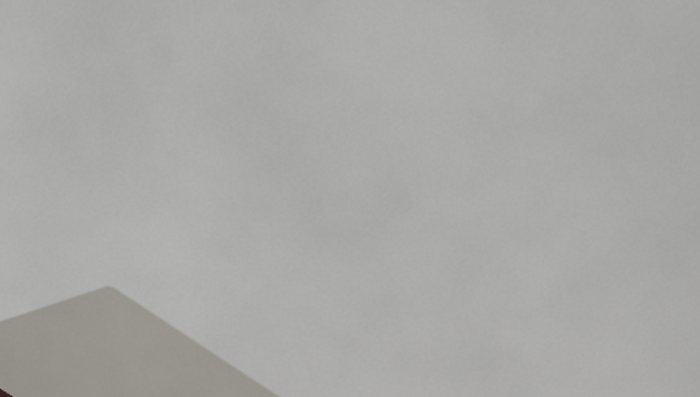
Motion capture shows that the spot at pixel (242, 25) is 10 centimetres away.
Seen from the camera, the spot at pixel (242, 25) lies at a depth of 10 centimetres.
